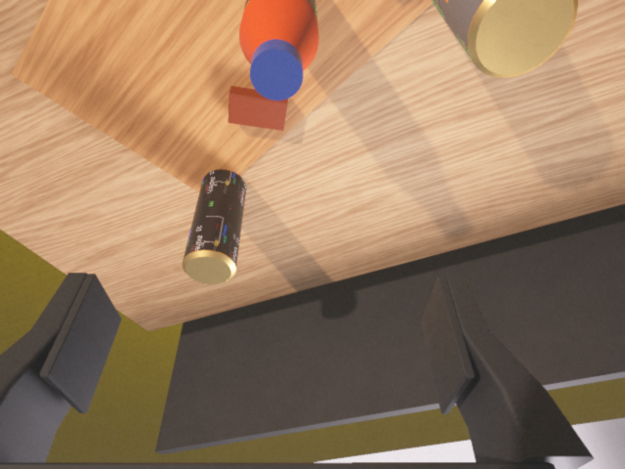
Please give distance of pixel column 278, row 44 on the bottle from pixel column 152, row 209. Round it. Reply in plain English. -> approx 0.37 metres
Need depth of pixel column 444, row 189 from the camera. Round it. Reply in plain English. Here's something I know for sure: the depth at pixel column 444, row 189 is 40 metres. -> I think there's been a mix-up: it looks like 0.51 metres, not 40 metres.
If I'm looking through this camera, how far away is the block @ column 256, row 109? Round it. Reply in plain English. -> It's roughly 0.4 metres from the lens.
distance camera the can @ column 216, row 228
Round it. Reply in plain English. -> 0.41 metres.
